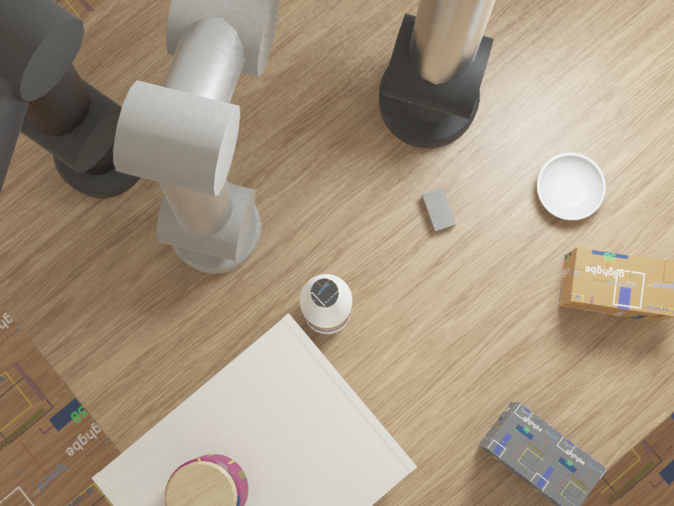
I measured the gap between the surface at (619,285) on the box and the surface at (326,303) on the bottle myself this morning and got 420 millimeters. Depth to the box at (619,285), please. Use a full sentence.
In camera coordinates, the box at (619,285) has a depth of 1477 millimeters.

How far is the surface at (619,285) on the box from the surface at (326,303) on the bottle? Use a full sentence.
Measured in 3D, the distance from the surface at (619,285) on the box to the surface at (326,303) on the bottle is 420 millimeters.

